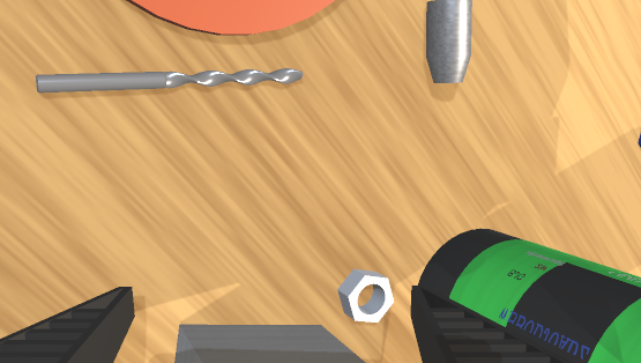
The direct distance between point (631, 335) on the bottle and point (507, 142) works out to 3.1 inches.
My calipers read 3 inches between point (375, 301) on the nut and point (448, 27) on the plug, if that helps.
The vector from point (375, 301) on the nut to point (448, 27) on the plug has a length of 3 inches.
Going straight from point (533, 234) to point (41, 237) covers 5.7 inches.
